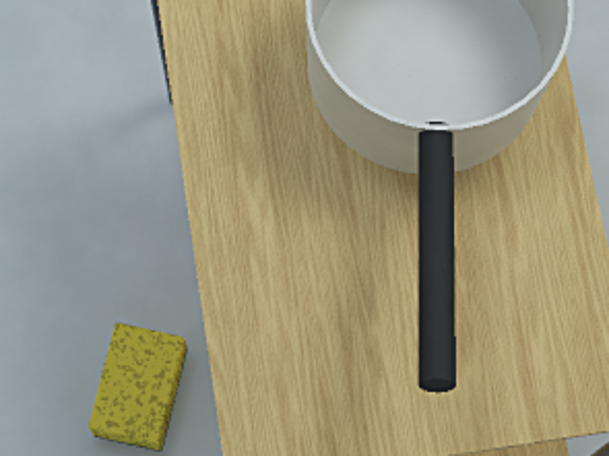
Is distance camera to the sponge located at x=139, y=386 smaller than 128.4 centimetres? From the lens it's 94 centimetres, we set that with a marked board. yes
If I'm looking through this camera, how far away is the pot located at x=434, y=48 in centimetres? 81.1
